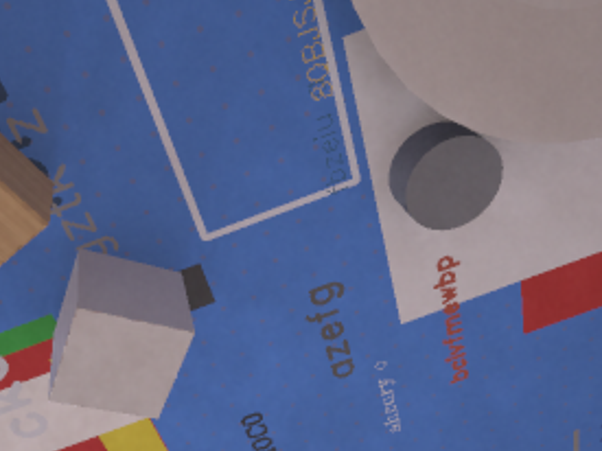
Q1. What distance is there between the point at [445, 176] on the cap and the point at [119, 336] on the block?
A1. about 13.7cm

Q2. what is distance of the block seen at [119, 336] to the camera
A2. about 21.7cm

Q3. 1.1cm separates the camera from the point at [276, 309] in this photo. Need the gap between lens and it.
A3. I think there's been a mix-up: it looks like 28.5cm, not 1.1cm.

